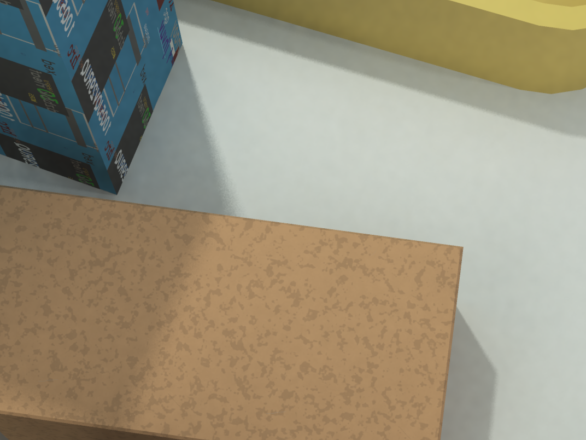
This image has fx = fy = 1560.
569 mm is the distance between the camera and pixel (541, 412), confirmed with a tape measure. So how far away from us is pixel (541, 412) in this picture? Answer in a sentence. The stated value is 569 mm.
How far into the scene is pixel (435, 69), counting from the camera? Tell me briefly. 613 mm.
